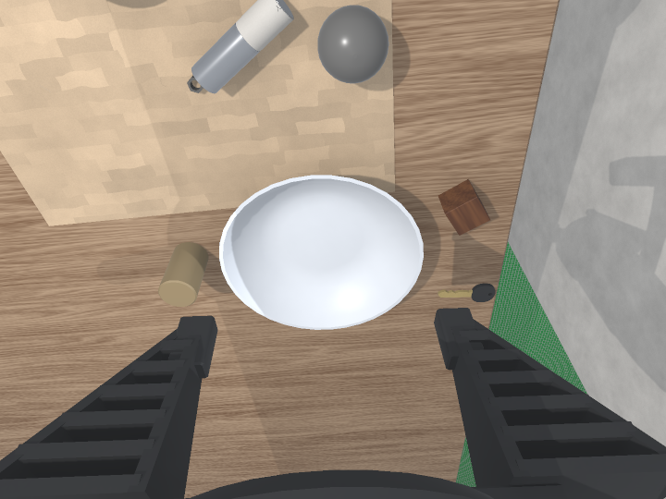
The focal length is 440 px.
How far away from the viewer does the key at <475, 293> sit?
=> 429 mm
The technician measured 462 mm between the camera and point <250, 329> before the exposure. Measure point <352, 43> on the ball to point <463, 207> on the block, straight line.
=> 152 mm
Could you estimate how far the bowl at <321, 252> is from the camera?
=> 390 mm
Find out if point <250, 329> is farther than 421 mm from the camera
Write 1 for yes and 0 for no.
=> 1
